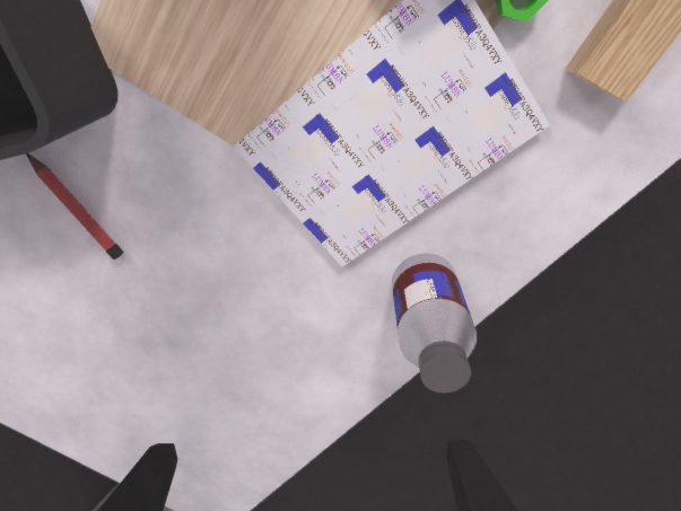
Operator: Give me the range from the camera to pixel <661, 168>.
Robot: ~0.343 m
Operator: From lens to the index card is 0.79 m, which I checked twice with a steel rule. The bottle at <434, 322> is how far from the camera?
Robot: ~0.308 m
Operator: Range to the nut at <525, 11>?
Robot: ~0.287 m
